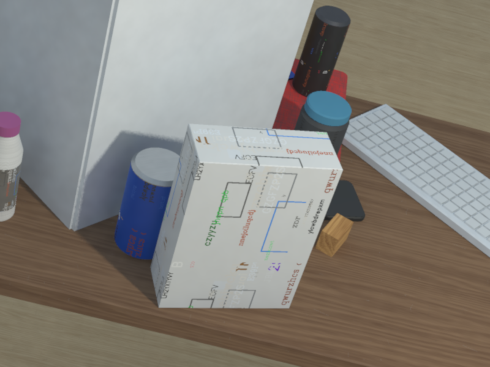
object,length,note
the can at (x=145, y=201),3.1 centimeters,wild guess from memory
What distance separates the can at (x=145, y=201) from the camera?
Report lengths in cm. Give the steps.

Actual size ≈ 13.1 cm
Edge pixels: (130, 255), (158, 148)
Size in the image = √((158 - 130)² + (255 - 148)²) = 111 px
Focal length ≈ 1050 px
Depth = focal length · actual size / size in the image = 1050 · 13.1 / 111 = 123.9 cm
